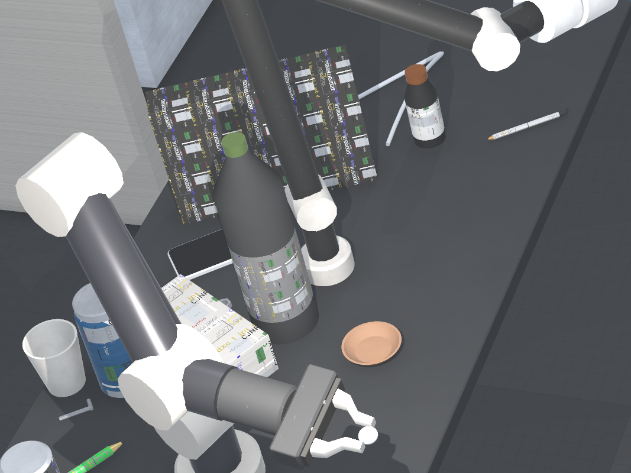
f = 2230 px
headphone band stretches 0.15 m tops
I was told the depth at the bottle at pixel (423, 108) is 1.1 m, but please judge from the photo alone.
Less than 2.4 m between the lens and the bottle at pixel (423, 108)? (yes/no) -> no
